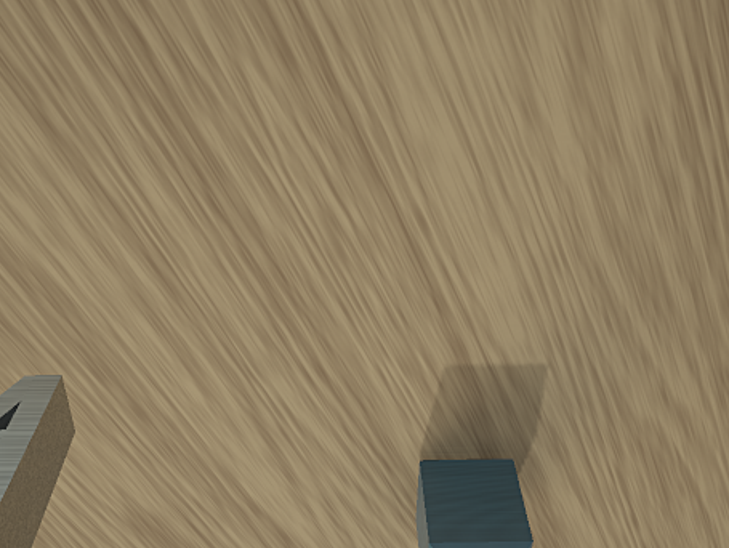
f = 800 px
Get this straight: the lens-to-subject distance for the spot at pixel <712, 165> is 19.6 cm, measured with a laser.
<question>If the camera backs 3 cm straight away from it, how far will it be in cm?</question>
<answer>22.6 cm</answer>
